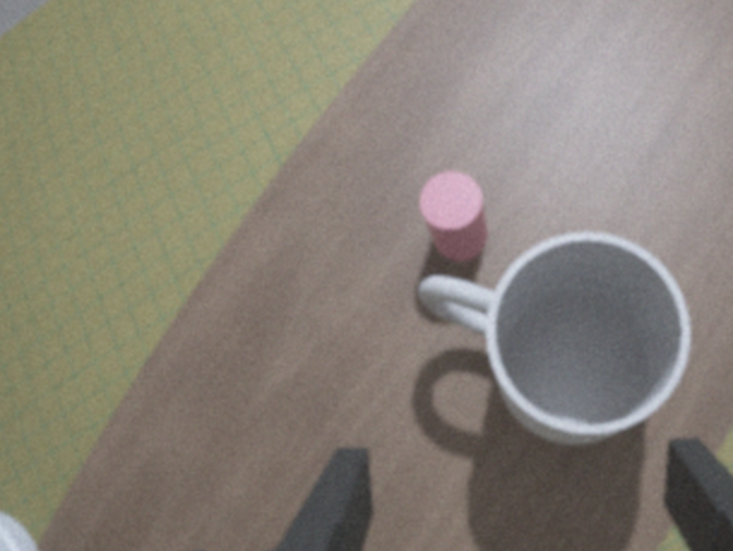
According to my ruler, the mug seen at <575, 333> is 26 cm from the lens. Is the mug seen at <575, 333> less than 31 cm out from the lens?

yes

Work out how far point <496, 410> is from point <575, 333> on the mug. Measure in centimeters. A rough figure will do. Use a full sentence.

Taking depth into account, point <575, 333> on the mug and point <496, 410> are 4 cm apart.

